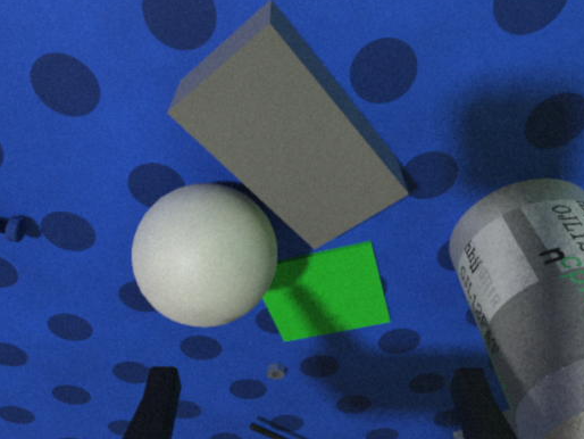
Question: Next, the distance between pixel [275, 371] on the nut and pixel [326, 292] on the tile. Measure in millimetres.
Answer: 72 millimetres

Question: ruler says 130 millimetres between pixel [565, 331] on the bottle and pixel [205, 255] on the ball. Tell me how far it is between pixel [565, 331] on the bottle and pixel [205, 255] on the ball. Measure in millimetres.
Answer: 130 millimetres

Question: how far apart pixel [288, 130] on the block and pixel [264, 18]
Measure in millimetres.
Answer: 38 millimetres

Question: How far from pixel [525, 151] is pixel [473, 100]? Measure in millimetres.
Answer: 38 millimetres

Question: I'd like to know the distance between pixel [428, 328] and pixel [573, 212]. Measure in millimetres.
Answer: 119 millimetres

